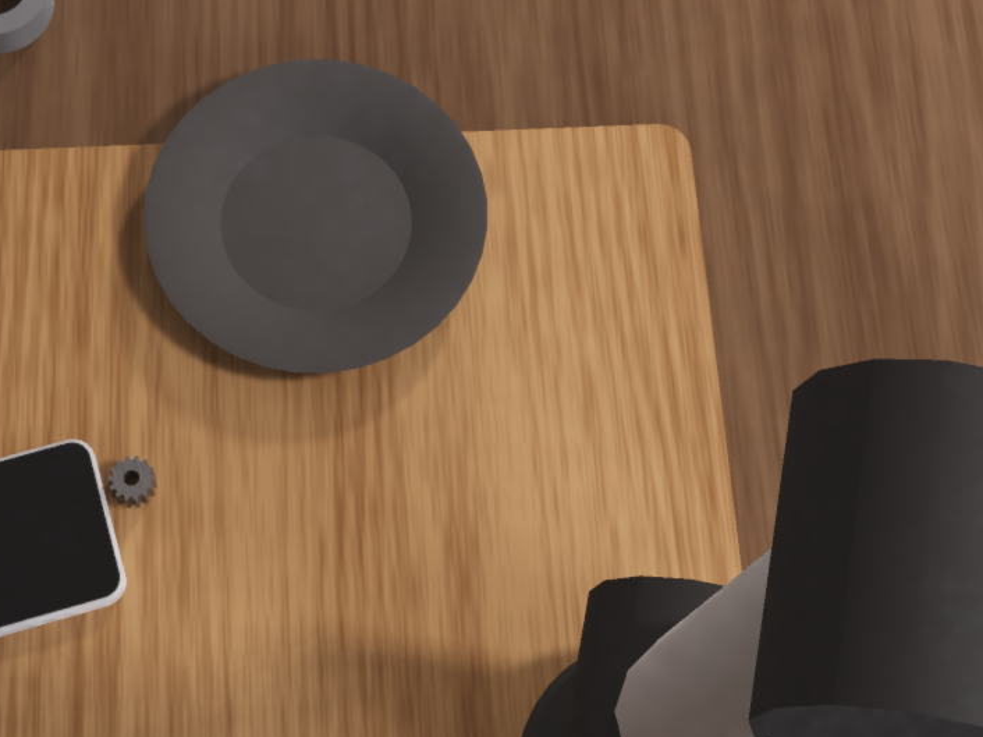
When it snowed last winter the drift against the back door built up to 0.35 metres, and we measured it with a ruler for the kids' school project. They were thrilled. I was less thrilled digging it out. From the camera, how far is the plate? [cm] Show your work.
Real size ≈ 15.5 cm
Edges: (144, 215), (486, 215)
Size in the image = 486 − 144 = 342 px
Focal length ≈ 2280 px
Distance = focal length × real size ÷ size in the image = 2280 × 15.5 ÷ 342 = 103.3 cm
